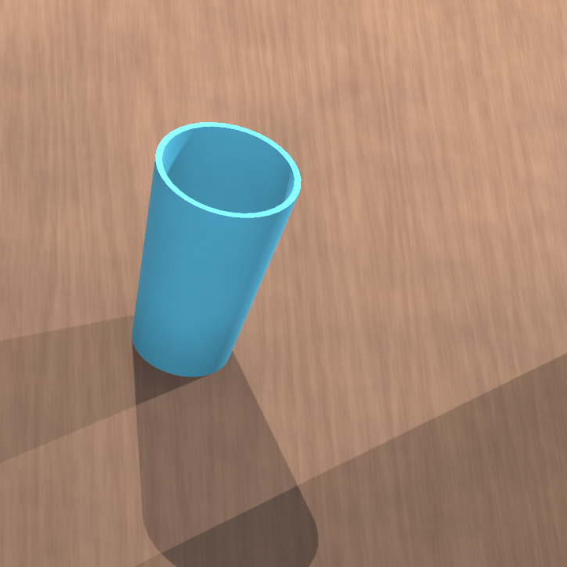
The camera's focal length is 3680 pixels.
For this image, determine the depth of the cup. ~159 cm
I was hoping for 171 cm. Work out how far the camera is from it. ~159 cm
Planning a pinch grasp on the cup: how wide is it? ~6 cm
